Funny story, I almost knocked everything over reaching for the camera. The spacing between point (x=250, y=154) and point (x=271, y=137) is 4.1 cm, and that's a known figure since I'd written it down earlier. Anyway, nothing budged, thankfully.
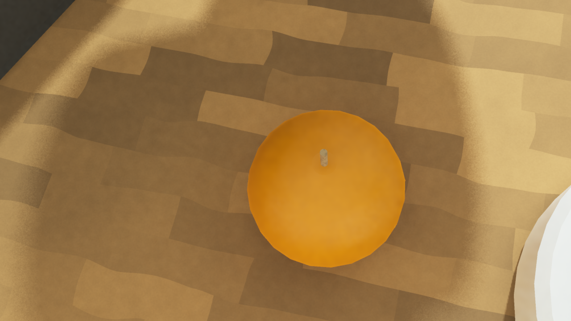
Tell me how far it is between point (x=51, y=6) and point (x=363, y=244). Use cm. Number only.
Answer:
16.1
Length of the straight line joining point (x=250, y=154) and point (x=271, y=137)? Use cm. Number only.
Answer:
4.1
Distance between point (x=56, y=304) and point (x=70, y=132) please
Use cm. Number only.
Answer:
6.6
